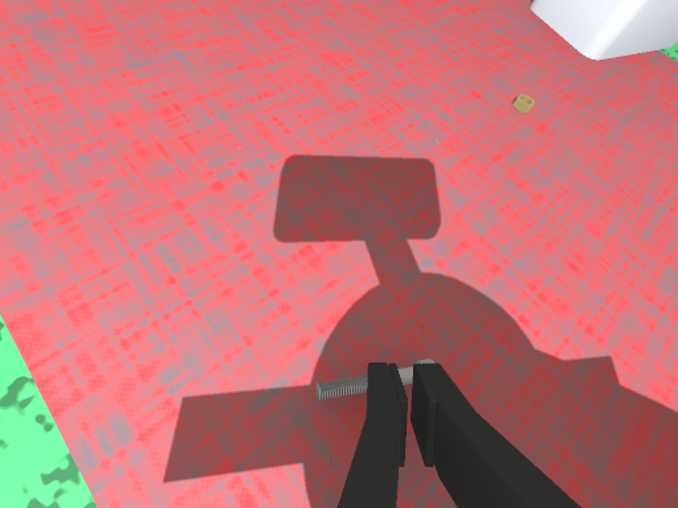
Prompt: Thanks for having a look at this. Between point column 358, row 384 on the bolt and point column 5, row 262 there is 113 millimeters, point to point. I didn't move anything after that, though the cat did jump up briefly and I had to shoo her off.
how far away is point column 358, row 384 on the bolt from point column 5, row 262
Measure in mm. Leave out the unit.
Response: 113

